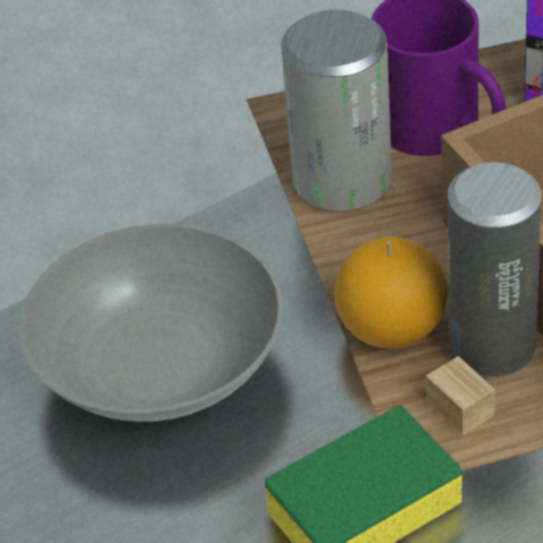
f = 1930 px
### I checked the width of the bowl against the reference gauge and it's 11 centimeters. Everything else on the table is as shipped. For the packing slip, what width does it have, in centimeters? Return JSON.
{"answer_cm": 11}

